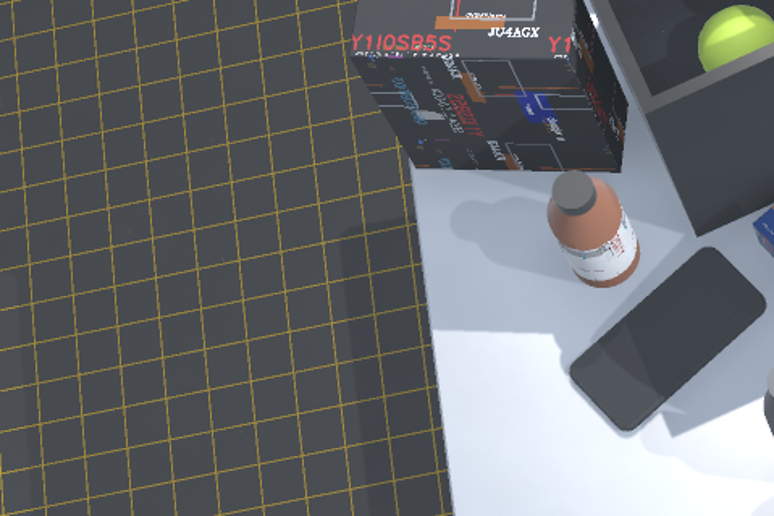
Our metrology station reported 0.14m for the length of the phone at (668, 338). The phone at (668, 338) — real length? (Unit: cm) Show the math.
Real size ≈ 14.0 cm, as given
Answer: 14.0 cm
